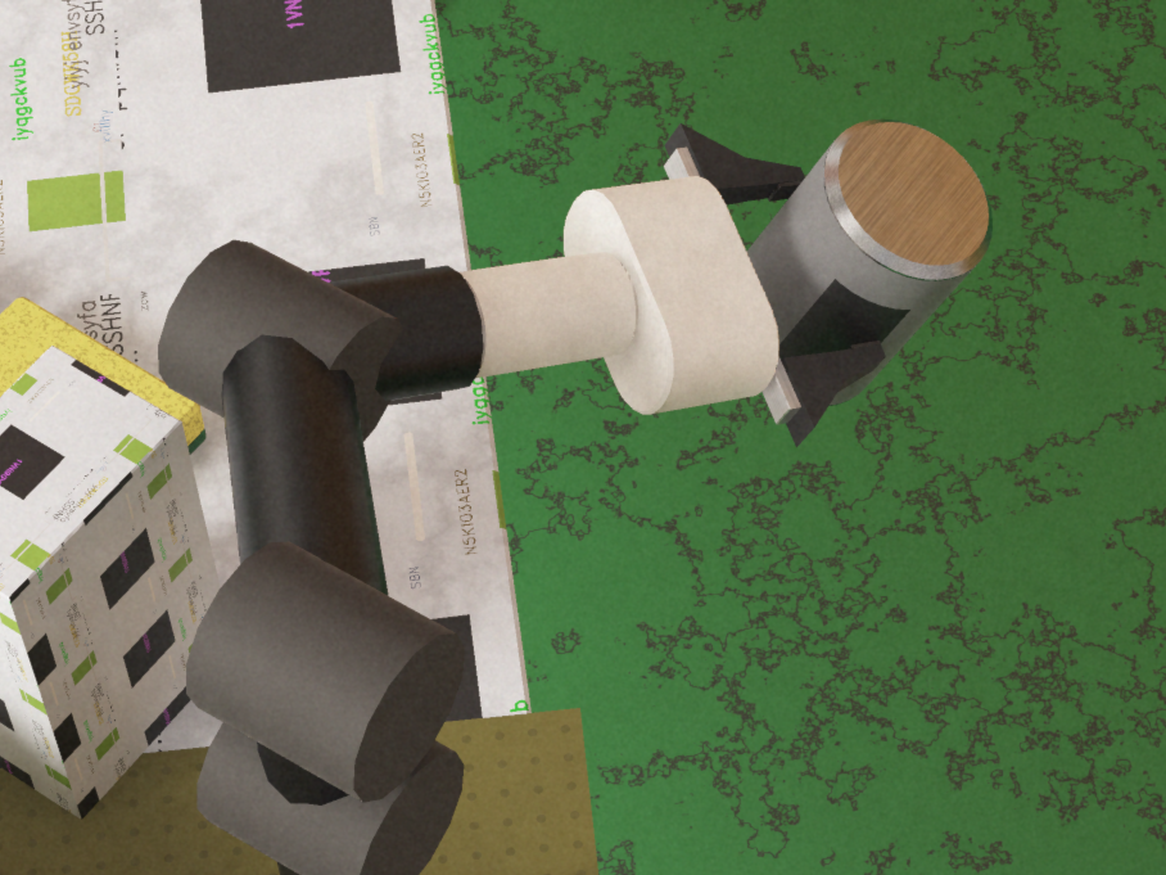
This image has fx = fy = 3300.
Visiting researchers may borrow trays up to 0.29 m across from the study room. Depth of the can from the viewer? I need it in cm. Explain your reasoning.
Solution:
Physical size ≈ 10.3 cm
Opposite edges: (779, 342), (953, 149)
Size in pixels = √((953 − 779)² + (342 − 149)²) = 260 px
Depth = focal length × physical size / size in pixels = 3300 × 10.3 / 260 = 130.7 cm
